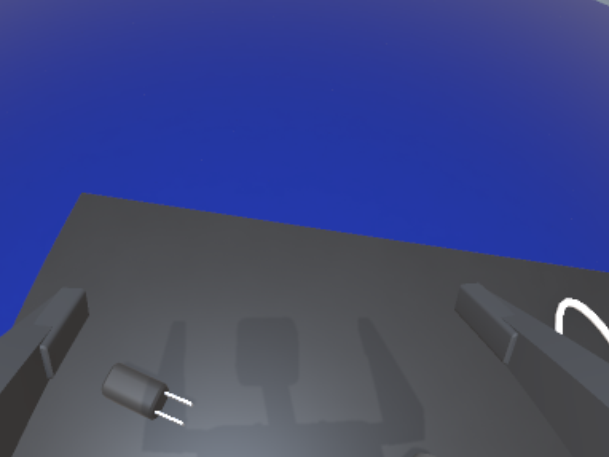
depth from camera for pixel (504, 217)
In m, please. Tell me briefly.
1.324 m, roughly.
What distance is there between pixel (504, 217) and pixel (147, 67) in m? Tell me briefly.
approx 1.548 m
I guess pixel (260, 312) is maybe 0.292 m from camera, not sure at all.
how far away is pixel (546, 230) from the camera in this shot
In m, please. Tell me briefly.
Roughly 1.312 m.
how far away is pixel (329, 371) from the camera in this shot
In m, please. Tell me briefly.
I'd estimate 0.255 m.
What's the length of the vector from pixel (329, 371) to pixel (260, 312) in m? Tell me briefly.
Straight line: 0.06 m.
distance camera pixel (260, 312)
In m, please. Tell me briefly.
0.275 m or so.
